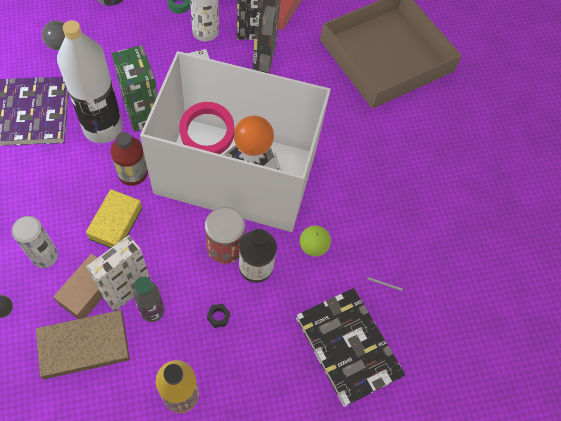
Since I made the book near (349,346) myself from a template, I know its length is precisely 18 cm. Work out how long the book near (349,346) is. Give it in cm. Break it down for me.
Actual size ≈ 18.0 cm (as stated)
So the length is 18.0 cm.
